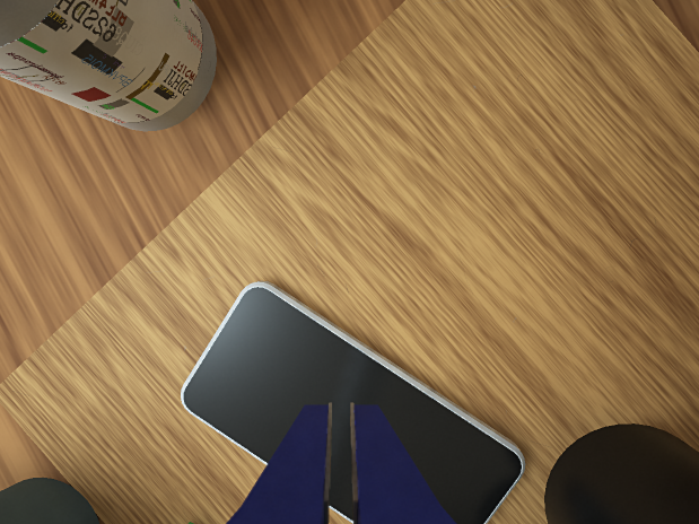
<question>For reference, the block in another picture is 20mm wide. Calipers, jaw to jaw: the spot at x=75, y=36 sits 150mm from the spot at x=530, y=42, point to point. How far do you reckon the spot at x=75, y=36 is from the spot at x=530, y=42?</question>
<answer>150mm</answer>
